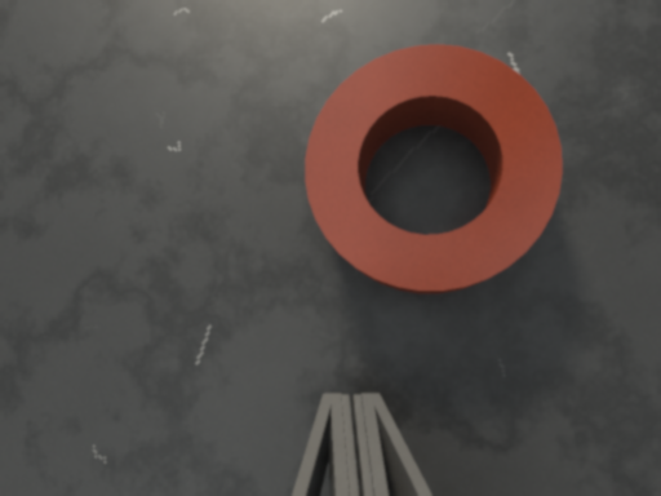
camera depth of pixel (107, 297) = 6 inches.
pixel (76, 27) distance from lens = 6 inches.
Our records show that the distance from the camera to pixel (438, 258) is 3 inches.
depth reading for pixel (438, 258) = 3 inches.
